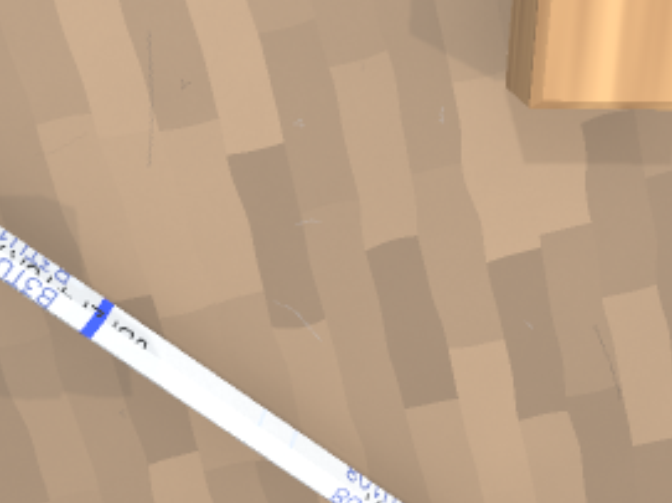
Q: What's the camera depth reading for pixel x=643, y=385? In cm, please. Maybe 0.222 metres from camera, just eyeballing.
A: around 18 centimeters
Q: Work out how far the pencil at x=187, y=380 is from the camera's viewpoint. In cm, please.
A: around 16.7 centimeters
